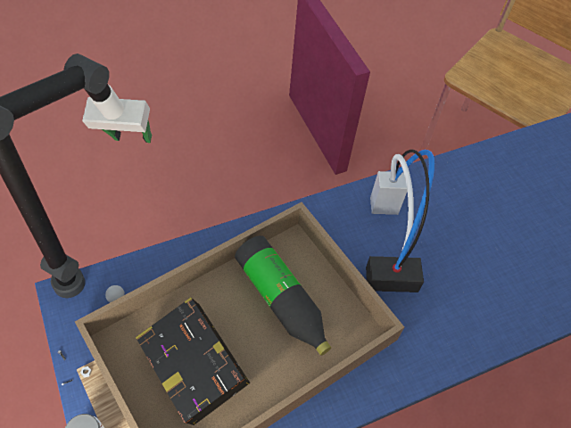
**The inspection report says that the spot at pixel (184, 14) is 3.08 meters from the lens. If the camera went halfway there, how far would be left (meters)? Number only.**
1.54

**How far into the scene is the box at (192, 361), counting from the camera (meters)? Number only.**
1.26

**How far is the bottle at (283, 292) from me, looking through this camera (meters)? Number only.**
1.35

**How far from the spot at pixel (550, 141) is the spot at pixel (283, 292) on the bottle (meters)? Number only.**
0.98

